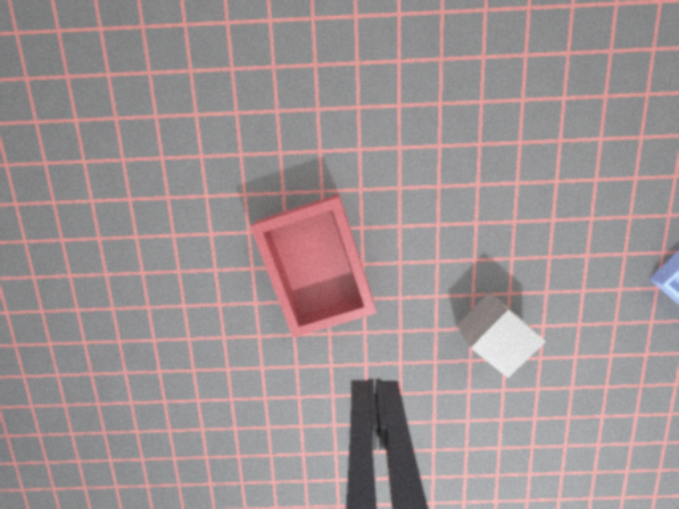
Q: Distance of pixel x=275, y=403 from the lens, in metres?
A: About 0.384 m.
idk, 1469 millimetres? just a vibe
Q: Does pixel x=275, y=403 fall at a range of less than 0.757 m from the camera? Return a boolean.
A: True
